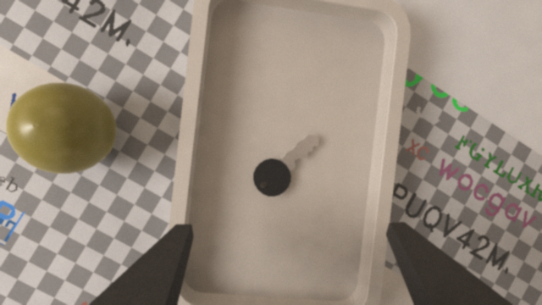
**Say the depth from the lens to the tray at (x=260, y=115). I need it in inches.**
6.8

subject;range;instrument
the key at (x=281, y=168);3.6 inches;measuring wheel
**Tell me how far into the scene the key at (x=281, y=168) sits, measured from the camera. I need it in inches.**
3.6

